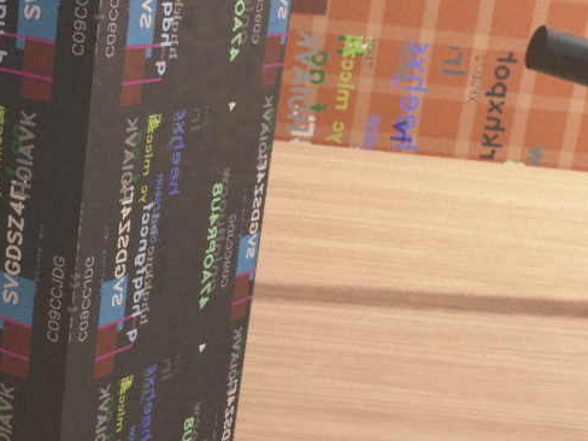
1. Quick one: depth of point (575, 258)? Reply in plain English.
Estimated at 75.8 centimeters.
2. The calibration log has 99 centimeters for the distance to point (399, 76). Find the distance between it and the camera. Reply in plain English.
Based on your figure, 99 centimeters.
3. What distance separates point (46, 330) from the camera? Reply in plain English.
The depth is 24.6 centimeters.
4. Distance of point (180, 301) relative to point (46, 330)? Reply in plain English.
It comes to 4 centimeters.
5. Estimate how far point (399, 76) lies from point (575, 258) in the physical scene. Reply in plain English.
It comes to 27.5 centimeters.
